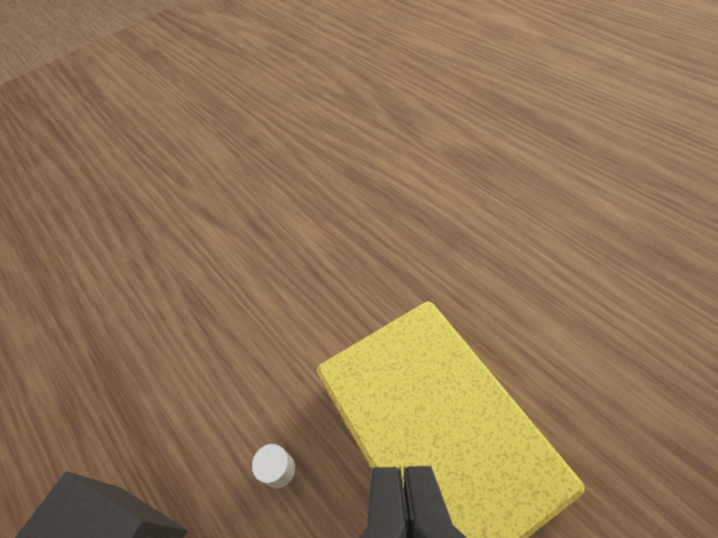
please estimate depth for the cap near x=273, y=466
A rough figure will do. About 0.21 m.
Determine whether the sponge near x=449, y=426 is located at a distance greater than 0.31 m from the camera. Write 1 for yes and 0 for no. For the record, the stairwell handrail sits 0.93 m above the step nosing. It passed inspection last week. 0.
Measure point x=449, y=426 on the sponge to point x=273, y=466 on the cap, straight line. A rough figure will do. About 0.09 m.
